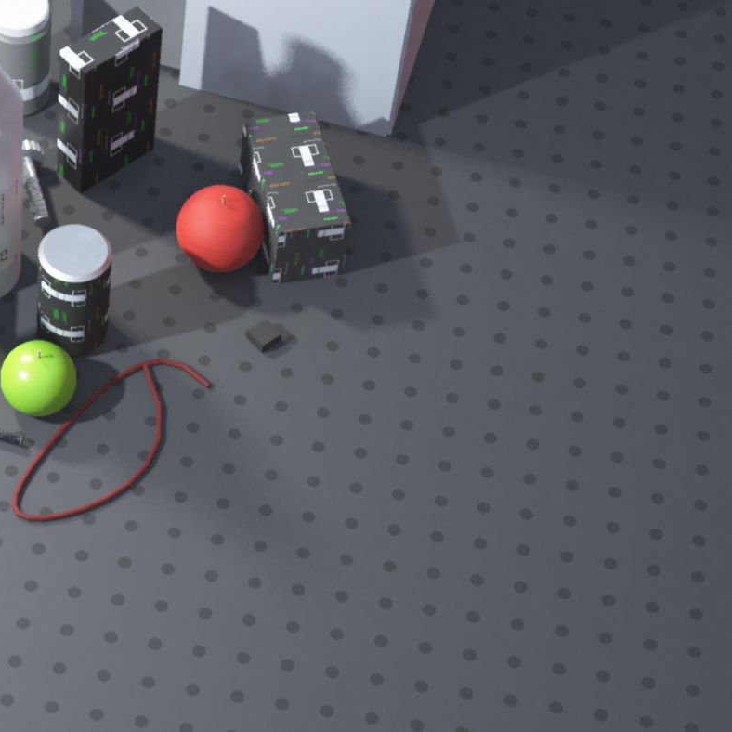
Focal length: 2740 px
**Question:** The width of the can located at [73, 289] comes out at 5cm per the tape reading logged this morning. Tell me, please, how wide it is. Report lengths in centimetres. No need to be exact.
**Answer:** 5cm.

